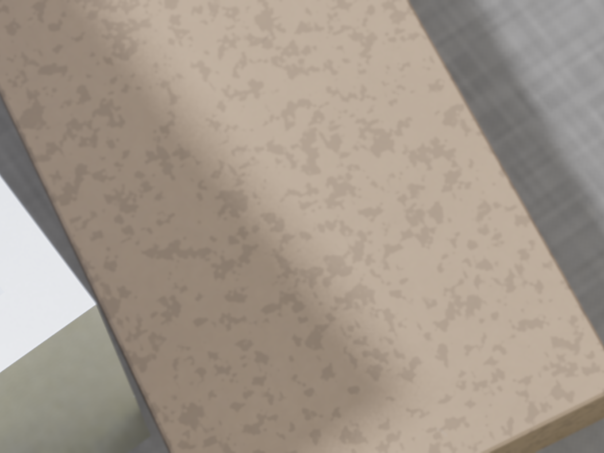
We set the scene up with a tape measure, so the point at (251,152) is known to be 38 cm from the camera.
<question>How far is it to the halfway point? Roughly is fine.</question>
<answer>That would be 19 cm.</answer>
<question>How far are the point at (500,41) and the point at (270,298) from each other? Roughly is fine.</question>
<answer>It comes to 9 cm.</answer>
